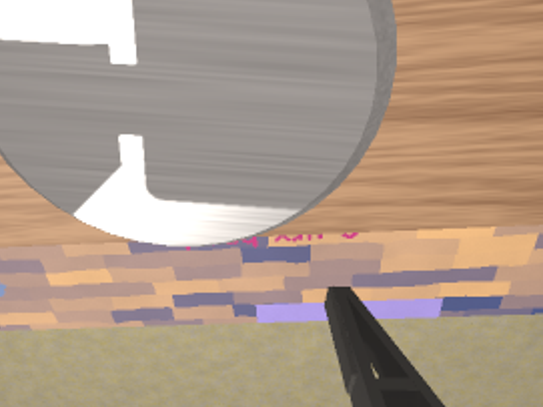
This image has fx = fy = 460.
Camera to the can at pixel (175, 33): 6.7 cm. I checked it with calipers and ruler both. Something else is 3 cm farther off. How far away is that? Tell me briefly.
That comes to 9.7 cm.
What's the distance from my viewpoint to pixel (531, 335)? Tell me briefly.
The z-distance from the camera to pixel (531, 335) is 177.6 cm.
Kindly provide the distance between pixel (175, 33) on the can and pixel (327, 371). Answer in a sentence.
Measured in 3D, the distance from pixel (175, 33) on the can to pixel (327, 371) is 193.3 cm.
